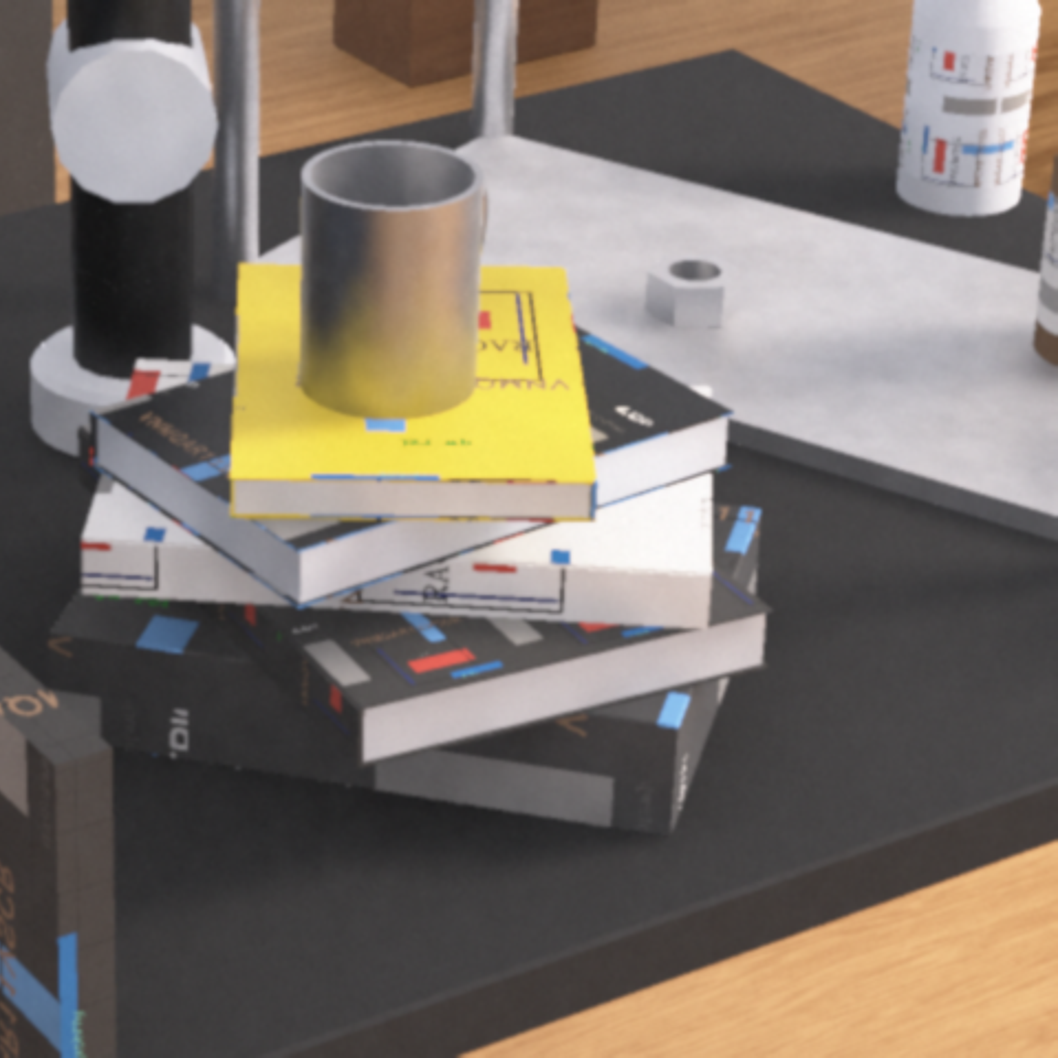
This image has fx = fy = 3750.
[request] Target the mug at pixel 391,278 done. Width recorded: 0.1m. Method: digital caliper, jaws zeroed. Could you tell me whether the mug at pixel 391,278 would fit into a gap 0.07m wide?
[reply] Nope
